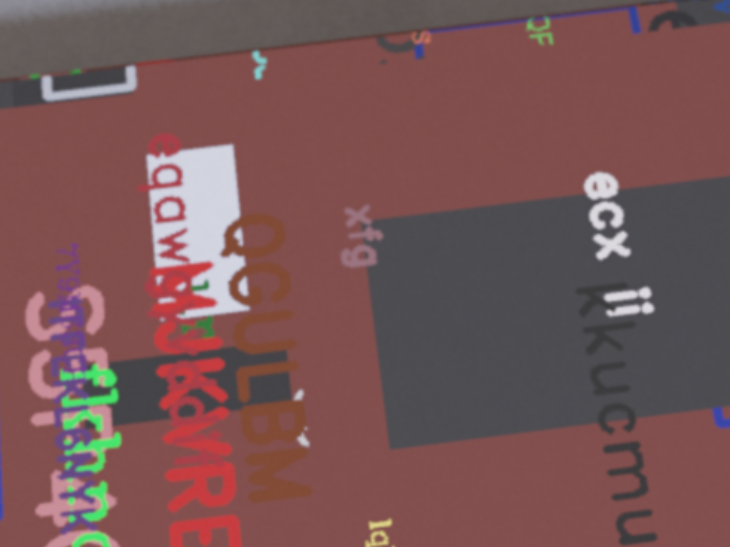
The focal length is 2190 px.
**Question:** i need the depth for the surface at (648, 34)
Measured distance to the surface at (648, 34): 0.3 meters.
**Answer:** 0.3 meters

